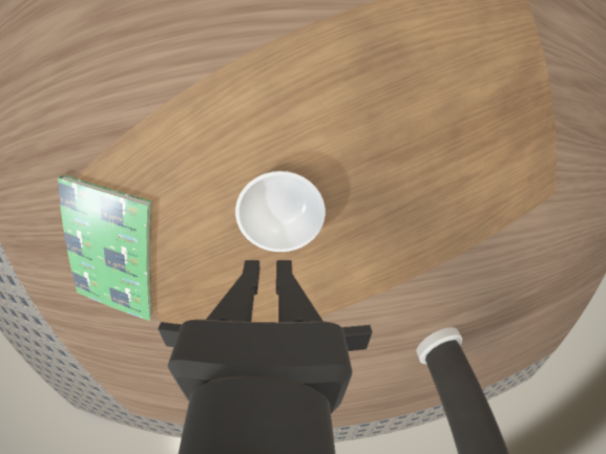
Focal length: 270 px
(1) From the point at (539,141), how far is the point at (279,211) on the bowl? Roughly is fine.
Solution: 36 centimetres
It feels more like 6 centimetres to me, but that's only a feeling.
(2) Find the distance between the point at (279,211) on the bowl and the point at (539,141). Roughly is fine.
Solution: 36 centimetres
